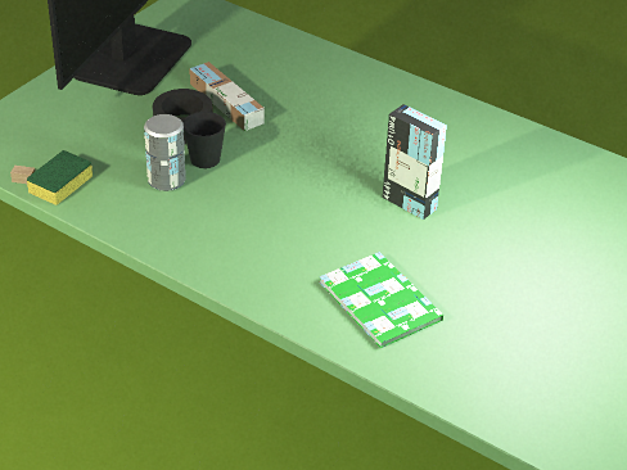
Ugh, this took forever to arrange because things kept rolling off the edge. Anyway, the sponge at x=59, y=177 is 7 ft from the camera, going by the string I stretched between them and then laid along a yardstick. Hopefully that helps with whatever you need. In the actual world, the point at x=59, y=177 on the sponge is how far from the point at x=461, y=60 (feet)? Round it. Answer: Approximately 6 ft
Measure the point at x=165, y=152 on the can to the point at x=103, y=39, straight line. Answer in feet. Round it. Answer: Approximately 1 ft
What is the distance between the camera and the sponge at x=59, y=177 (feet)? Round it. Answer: 7 ft
